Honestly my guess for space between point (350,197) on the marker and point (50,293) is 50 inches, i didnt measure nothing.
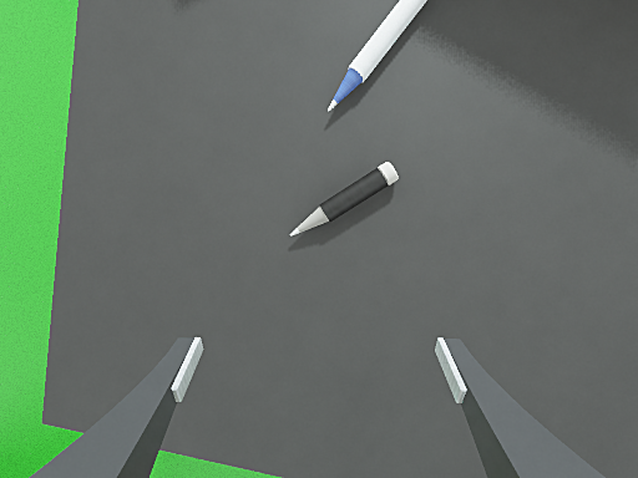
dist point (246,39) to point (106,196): 7 inches
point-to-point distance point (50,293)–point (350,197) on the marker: 57 inches
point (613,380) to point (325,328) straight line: 8 inches
